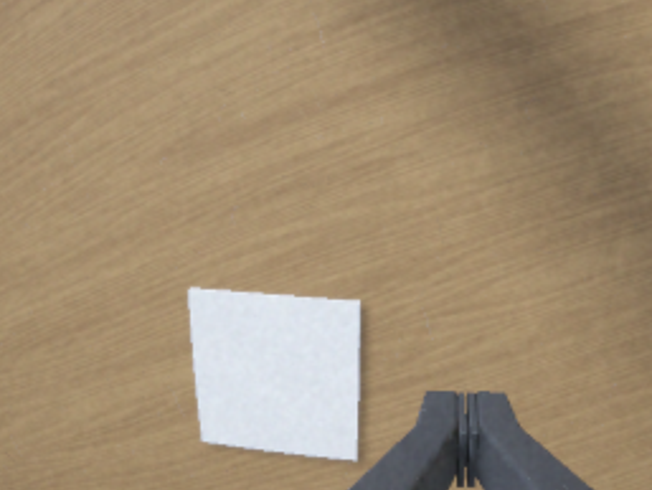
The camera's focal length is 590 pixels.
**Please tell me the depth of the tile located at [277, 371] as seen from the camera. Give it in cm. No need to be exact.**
31 cm

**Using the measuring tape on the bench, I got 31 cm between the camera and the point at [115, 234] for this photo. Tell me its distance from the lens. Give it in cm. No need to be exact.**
31 cm

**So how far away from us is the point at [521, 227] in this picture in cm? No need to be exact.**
26 cm

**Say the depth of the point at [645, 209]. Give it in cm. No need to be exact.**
25 cm

